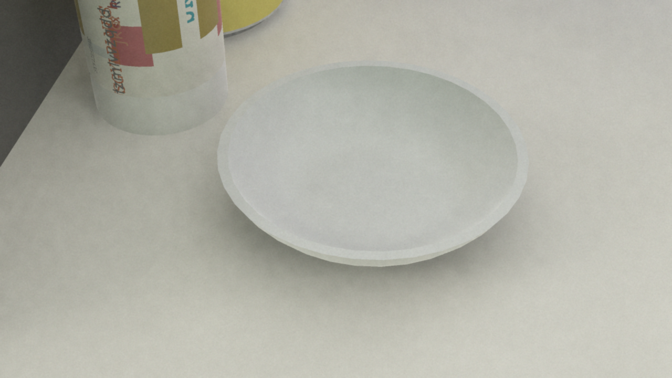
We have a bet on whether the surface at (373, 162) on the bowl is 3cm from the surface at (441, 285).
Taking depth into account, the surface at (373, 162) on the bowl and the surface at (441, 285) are 5cm apart.
